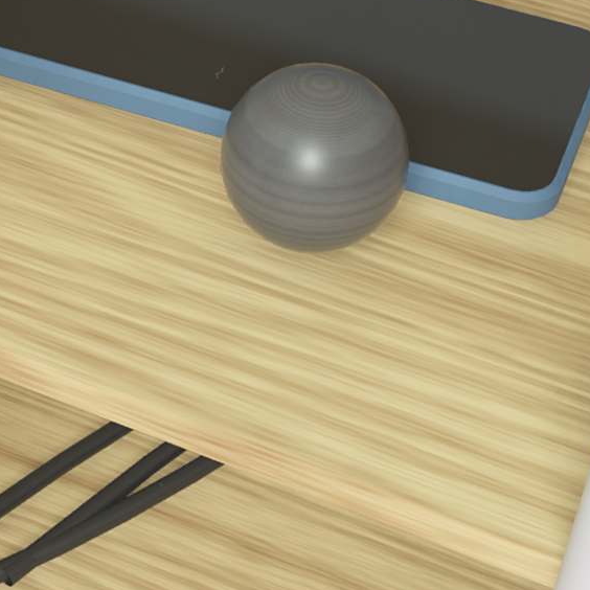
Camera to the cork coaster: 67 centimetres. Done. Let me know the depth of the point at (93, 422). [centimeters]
Roughly 52.2 centimetres.
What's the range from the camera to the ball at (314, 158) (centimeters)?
Close to 33.7 centimetres.
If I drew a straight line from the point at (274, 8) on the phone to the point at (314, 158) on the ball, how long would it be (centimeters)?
Estimated: 9 centimetres.
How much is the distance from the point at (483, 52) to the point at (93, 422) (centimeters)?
Somewhere around 18.4 centimetres.
